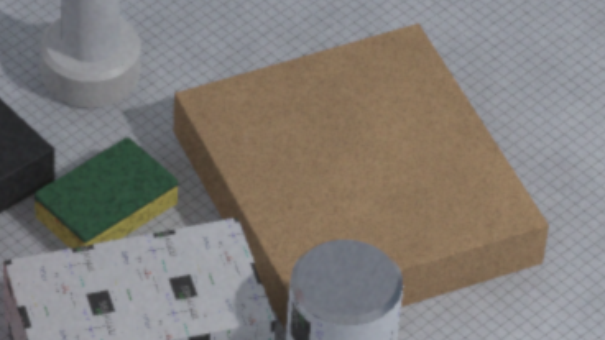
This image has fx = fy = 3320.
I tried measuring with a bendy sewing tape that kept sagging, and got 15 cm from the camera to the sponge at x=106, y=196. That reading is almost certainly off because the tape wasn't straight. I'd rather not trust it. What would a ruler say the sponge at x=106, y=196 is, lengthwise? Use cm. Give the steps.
Distance ≈ 234.2 cm
Edges: (52, 231), (160, 165)
Size in pixels = sqrt((160 - 52)^2 + (231 - 165)^2) = 127 px
Real size = distance * size in pixels / focal length = 234.2 * 127 / 3320 = 9.0 cm
